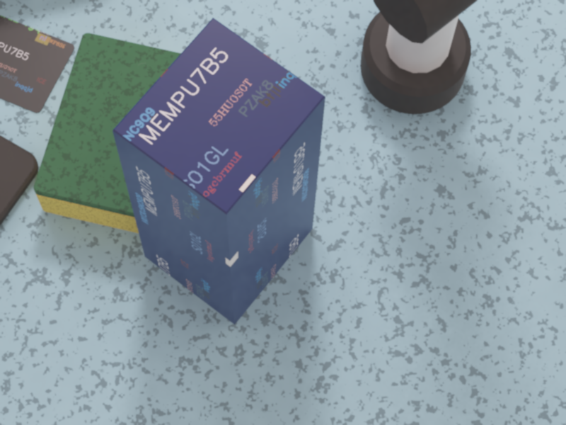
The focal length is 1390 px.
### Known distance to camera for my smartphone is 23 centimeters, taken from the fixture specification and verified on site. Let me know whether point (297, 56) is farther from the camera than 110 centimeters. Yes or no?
no

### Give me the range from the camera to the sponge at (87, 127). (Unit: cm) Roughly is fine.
~85 centimeters

